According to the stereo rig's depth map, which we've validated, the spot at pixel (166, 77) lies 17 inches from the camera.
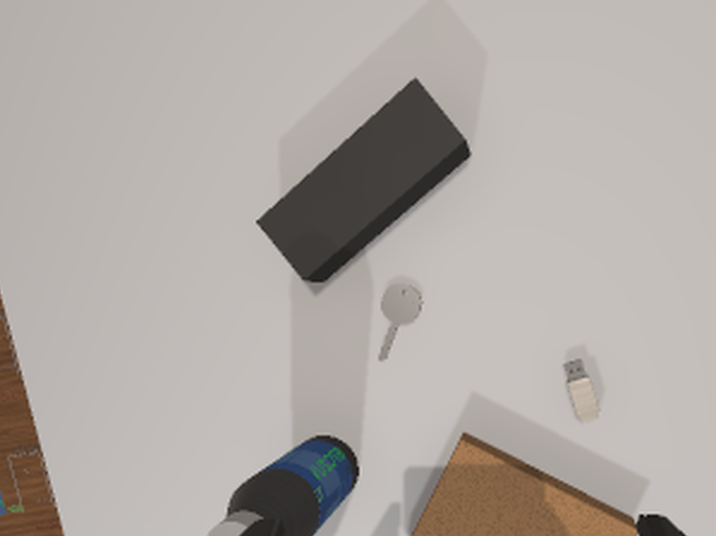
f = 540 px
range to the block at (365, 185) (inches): 14
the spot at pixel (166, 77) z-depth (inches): 17
